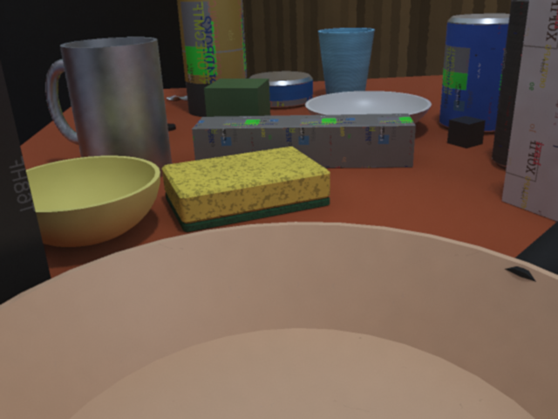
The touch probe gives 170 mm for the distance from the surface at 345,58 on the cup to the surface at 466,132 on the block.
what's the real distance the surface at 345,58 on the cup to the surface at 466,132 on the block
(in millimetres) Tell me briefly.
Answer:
According to the information above, 170 mm.
